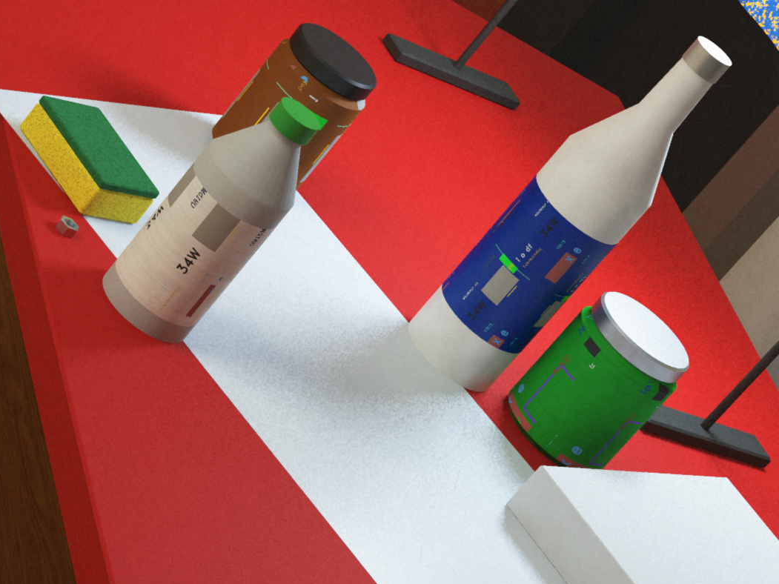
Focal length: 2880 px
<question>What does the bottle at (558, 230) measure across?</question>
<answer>0.07 m</answer>
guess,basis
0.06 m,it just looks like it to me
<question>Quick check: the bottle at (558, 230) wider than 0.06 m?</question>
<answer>Yep</answer>
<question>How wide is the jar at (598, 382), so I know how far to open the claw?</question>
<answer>0.09 m</answer>
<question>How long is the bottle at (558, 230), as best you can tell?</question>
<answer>0.31 m</answer>
